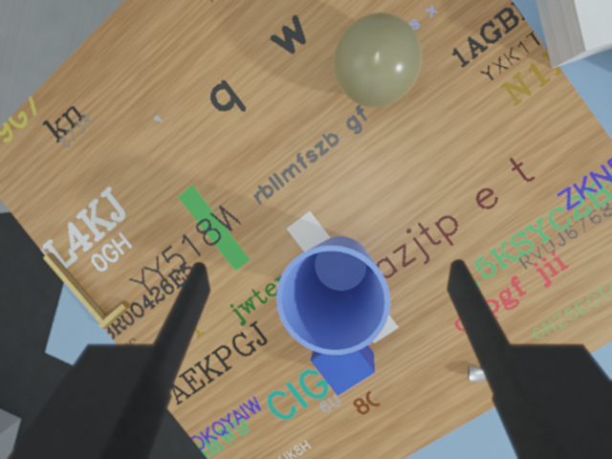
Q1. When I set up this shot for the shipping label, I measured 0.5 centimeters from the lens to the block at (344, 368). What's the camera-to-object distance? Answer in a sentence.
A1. It looks closer to 29.1 centimeters, so I'd double-check that 0.5 centimeters.

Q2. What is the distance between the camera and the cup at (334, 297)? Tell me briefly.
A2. Close to 30 centimeters.

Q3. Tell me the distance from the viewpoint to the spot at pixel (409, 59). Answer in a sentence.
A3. It's roughly 23.8 centimeters from the lens.

